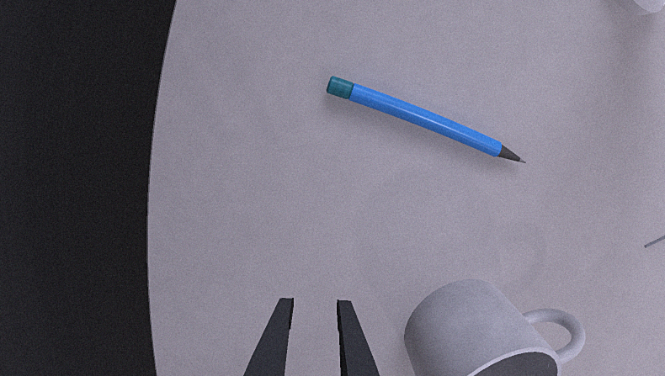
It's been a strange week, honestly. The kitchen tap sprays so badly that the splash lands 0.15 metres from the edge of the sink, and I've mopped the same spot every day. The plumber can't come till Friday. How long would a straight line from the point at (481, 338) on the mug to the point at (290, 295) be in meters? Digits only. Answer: 0.117
